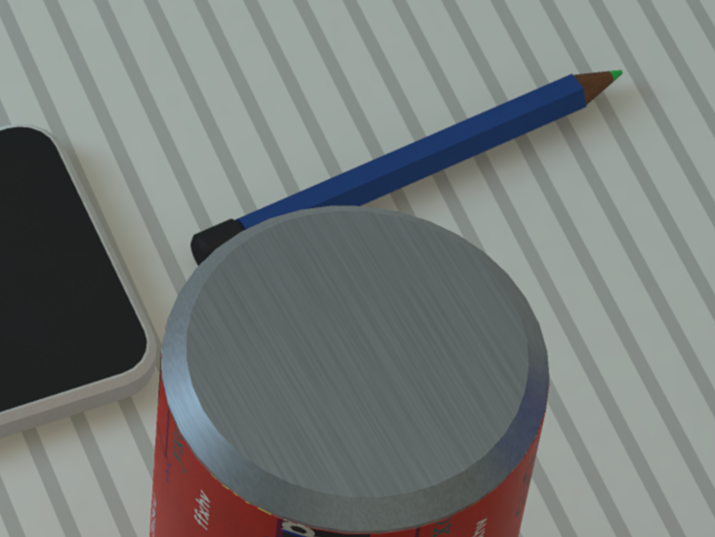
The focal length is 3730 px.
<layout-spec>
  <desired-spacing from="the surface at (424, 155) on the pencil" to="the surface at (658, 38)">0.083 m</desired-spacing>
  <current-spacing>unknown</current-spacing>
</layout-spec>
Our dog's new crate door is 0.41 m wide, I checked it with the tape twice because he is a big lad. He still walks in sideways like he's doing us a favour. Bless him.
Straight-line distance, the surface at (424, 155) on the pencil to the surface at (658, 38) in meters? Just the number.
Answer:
0.068
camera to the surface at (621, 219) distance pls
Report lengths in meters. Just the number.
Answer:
0.8
